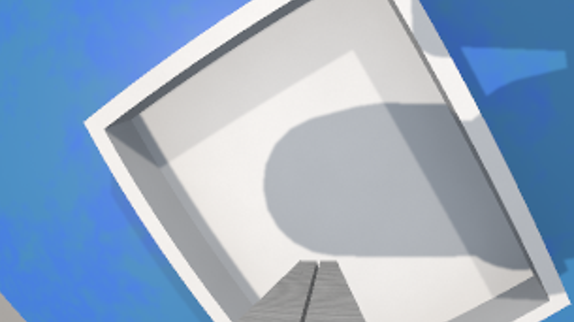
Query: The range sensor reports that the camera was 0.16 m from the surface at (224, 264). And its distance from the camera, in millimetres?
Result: 160
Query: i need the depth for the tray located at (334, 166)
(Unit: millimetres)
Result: 143
